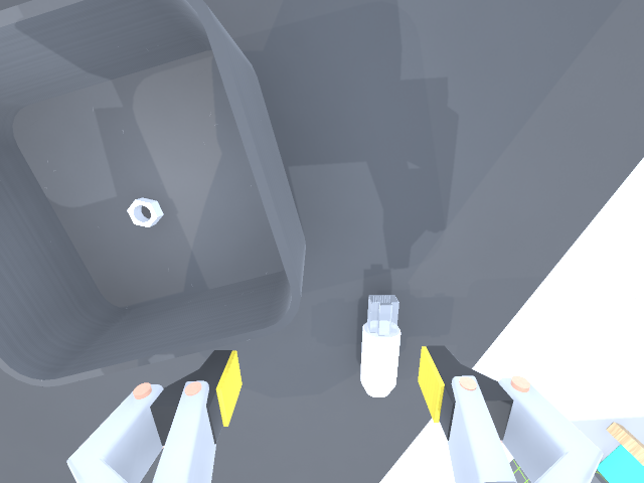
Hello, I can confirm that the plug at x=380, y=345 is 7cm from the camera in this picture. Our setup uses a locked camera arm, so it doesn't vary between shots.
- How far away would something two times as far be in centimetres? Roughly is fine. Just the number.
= 14
